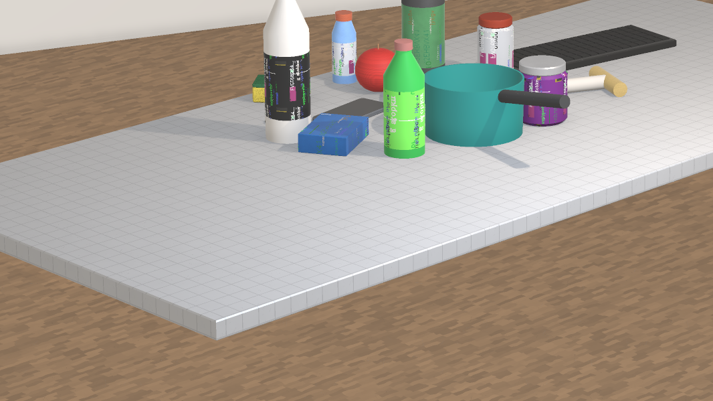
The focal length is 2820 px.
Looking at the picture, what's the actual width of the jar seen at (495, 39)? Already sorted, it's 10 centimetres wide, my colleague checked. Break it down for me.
Physical span ≈ 10.0 cm (as stated)
So the width is 10.0 cm.
